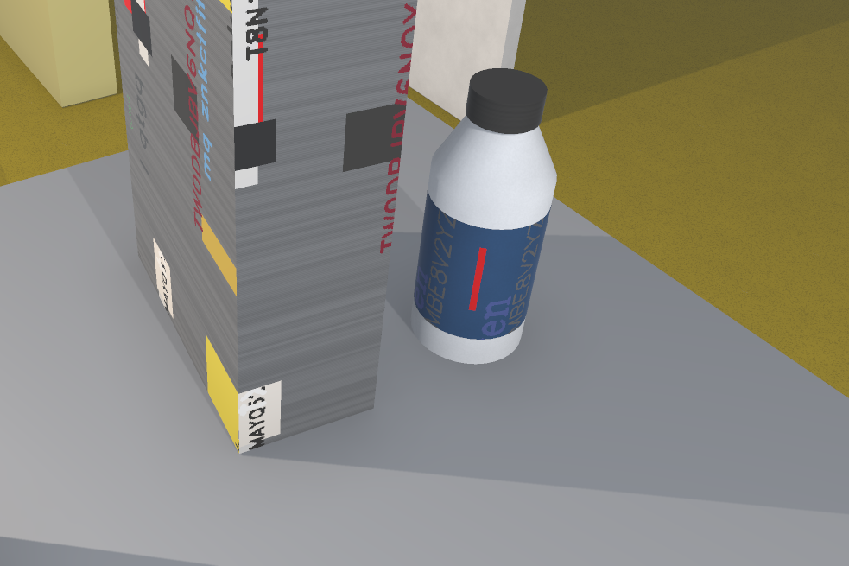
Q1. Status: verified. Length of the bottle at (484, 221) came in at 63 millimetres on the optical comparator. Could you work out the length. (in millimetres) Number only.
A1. 63

